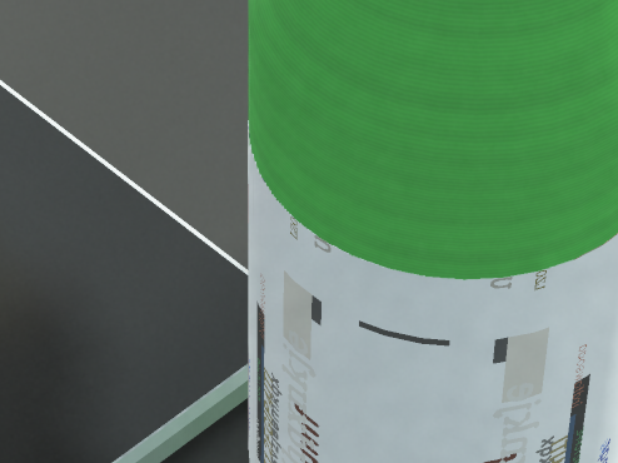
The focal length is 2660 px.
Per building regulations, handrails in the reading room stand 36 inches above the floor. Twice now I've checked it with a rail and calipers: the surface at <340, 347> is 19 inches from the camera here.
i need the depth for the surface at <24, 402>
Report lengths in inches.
24 inches
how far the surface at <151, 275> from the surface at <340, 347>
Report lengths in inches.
7 inches
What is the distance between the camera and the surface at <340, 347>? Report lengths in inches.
19 inches
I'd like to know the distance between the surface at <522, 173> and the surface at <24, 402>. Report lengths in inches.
8 inches
